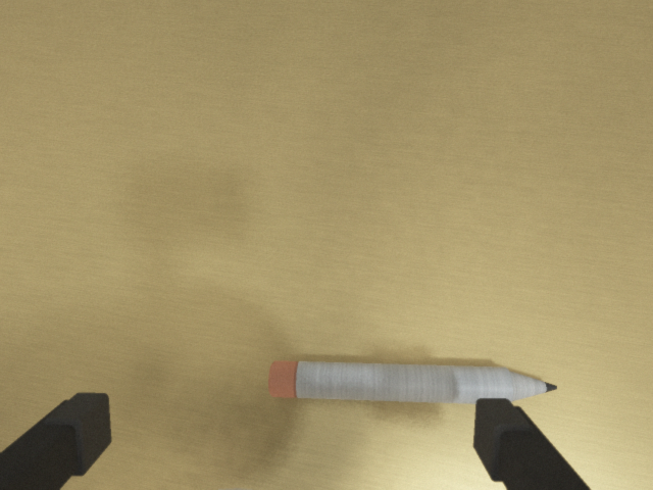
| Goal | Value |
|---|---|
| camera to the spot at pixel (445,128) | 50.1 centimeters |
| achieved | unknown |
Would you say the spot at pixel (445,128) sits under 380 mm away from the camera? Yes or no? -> Yes.
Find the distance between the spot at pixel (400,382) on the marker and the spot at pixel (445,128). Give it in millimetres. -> 125 mm.
